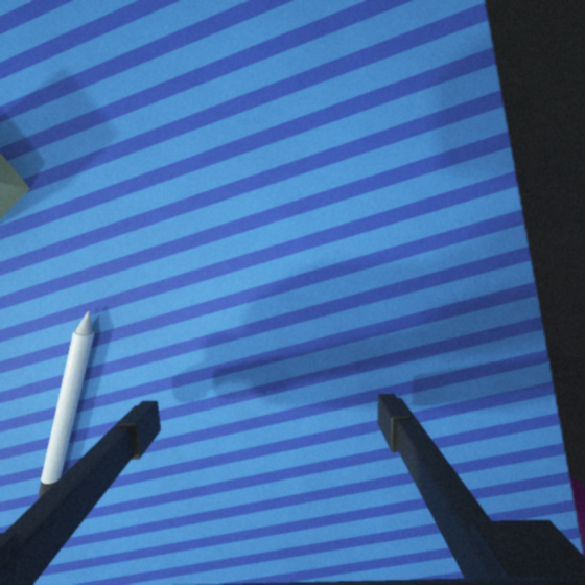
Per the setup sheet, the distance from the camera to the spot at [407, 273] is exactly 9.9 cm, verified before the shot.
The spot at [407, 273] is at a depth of 9.9 cm.
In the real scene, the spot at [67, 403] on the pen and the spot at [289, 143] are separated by 13.3 cm, point to point.
